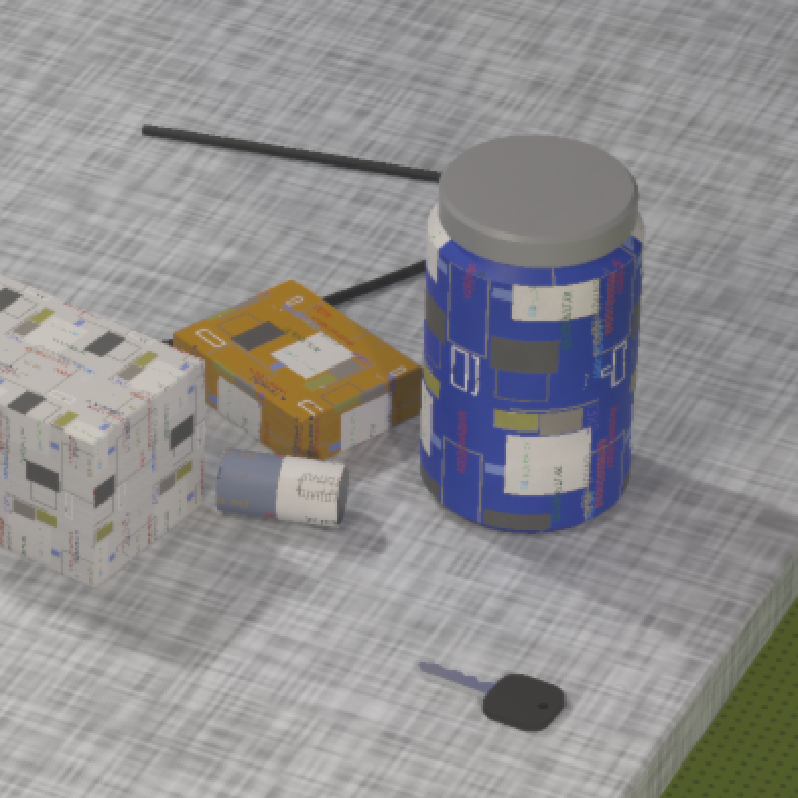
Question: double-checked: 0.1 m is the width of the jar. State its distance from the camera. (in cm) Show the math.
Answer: Real span = 10.0 cm (your figure)
Endpoints: (424, 327), (637, 340)
Span in the image = √((637 - 424)² + (340 - 327)²) = 213 px
Focal length ≈ 5780 px
Depth = focal length · real span / span in the image = 5780 · 10.0 / 213 = 271.4 cm
